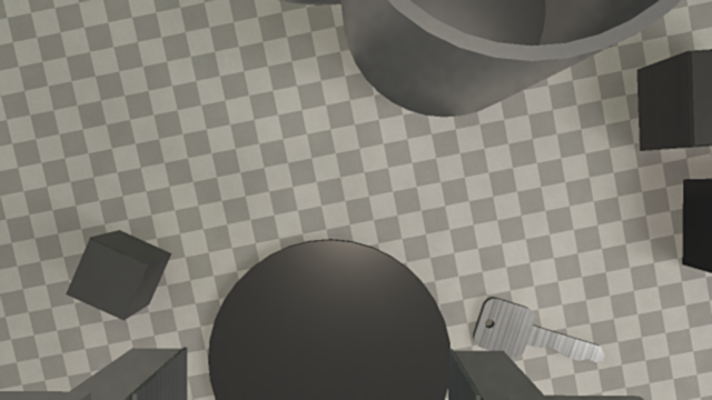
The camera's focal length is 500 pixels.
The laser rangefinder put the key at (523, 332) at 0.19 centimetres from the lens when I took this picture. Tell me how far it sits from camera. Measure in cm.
Roughly 20.7 centimetres. The 0.19 centimetres figure must have the wrong number or unit.
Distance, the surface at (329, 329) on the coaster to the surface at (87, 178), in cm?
12 centimetres
